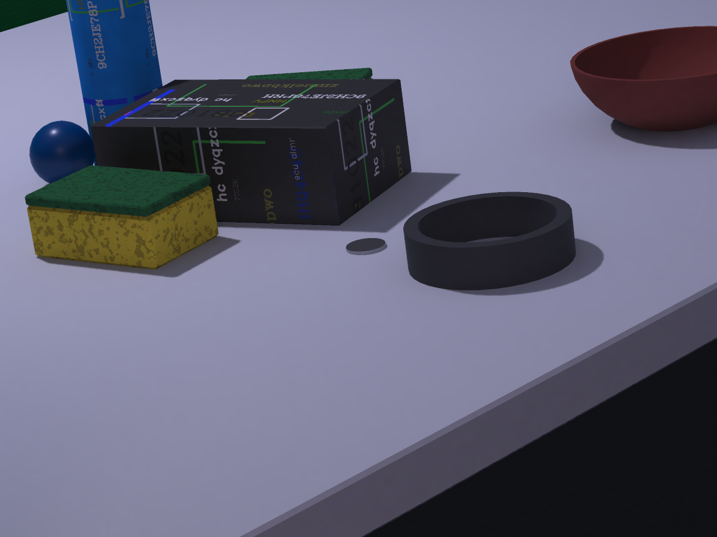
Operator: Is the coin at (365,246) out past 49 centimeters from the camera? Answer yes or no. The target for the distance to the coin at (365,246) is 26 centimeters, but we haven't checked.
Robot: Yes
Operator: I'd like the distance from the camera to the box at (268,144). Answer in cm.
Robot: 127.1 centimeters
